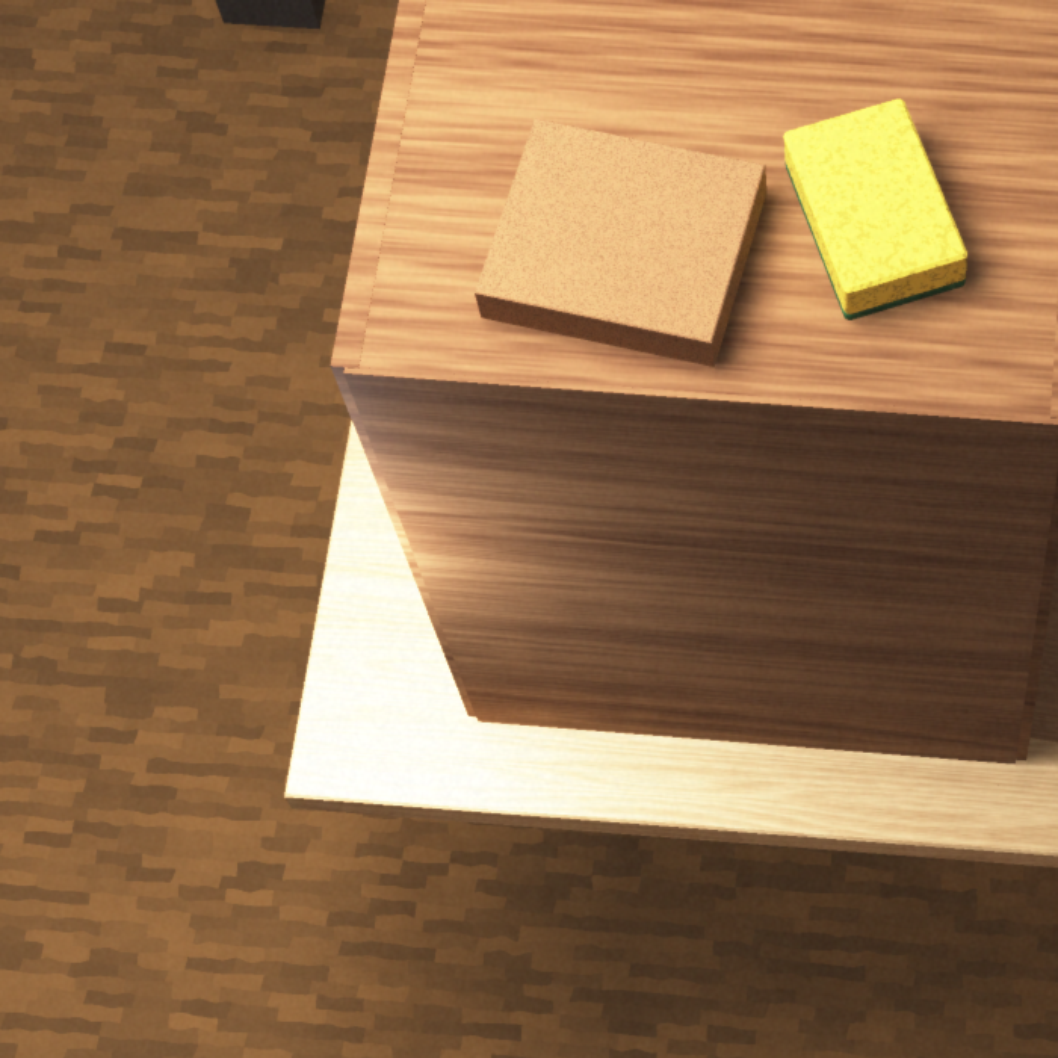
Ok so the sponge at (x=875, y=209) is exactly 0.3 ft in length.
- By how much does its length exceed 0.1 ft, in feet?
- 0.2 ft.
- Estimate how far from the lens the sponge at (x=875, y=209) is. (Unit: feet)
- 3.8 ft.
